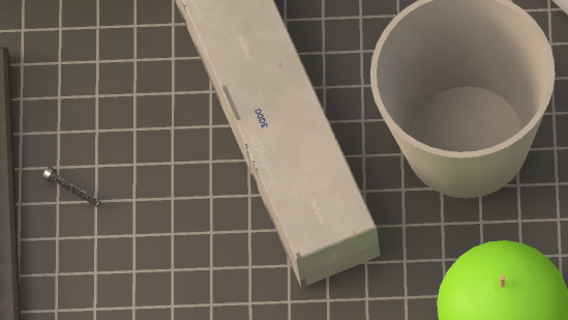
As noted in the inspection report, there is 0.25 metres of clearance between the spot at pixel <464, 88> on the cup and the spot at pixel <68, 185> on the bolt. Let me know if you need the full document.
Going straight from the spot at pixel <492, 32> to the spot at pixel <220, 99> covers 0.18 metres.
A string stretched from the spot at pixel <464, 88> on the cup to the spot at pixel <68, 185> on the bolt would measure 0.25 metres.
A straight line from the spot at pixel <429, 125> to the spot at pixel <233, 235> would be 0.14 metres long.
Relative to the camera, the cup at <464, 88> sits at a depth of 2.22 metres.
